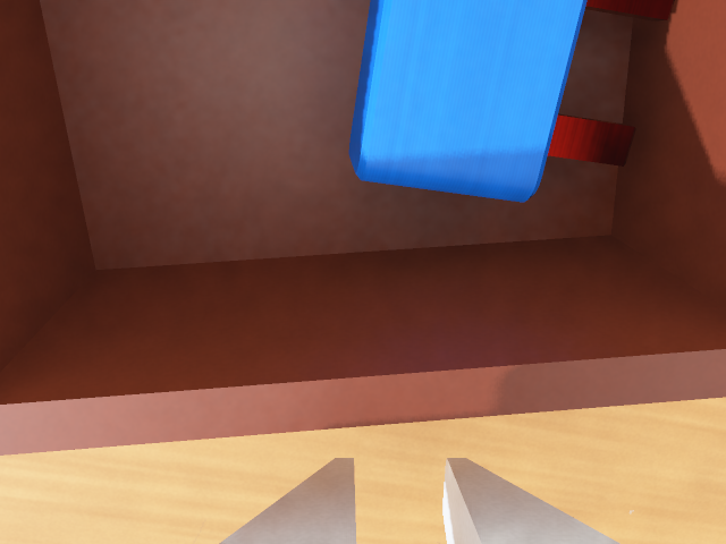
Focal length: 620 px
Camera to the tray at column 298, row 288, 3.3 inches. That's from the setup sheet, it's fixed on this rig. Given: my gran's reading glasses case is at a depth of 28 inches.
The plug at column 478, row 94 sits 2.8 inches from the camera.
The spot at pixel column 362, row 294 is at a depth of 3.2 inches.
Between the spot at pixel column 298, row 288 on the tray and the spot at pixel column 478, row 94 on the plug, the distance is 1.3 inches.
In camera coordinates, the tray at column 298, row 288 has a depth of 3.3 inches.
